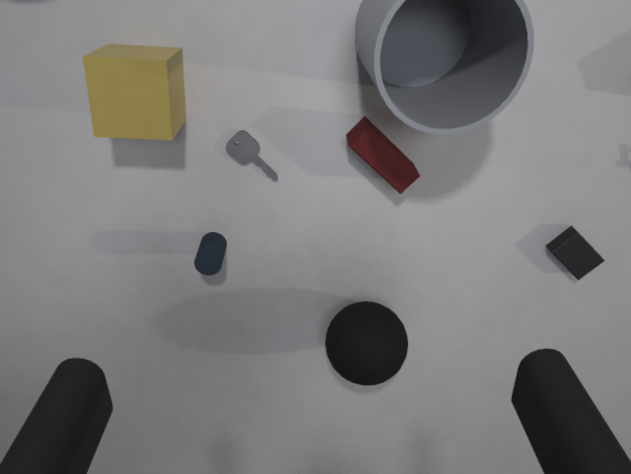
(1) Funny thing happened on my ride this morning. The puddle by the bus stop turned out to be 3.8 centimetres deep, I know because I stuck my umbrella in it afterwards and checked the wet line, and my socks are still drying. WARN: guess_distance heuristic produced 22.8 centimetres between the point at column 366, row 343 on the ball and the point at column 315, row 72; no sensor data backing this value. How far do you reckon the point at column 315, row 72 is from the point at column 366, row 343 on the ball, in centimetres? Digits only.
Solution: 19.8
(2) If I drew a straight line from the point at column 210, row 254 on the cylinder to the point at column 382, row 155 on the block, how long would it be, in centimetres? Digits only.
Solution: 14.3
